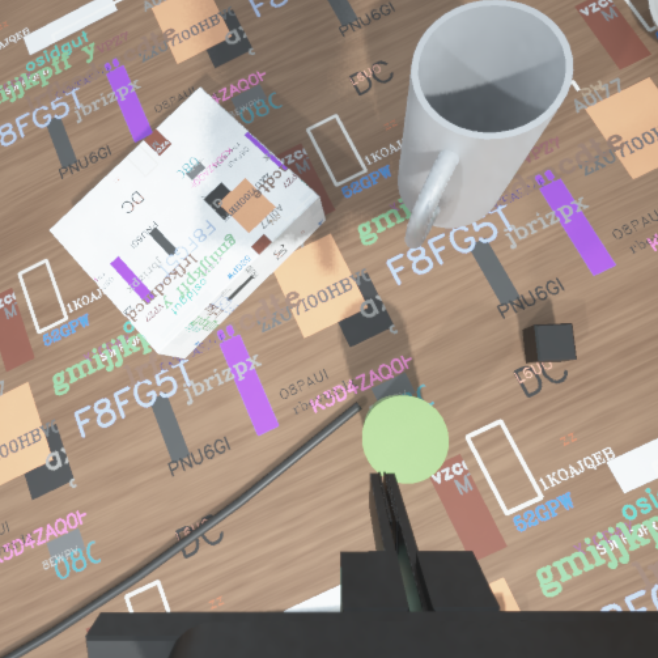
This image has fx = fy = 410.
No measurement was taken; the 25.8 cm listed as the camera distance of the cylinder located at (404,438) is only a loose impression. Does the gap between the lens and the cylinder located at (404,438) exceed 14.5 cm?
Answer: Yes.
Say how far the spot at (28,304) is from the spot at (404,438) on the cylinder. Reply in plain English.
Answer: It comes to 28.2 cm.
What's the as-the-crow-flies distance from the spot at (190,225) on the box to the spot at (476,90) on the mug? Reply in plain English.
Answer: Roughly 18.7 cm in a straight line.
